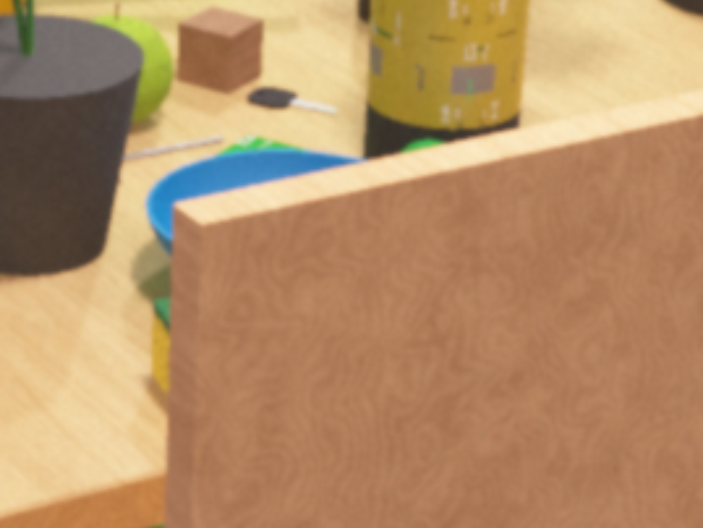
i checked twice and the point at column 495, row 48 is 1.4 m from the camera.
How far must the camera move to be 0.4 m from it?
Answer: 1 m
